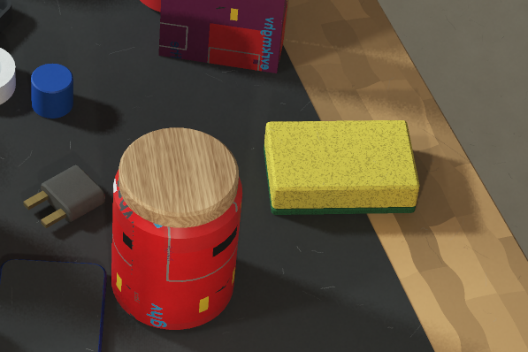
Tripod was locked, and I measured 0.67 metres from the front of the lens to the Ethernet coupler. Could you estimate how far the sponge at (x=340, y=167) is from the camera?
Roughly 1.4 metres
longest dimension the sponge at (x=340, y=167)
Roughly 0.11 metres
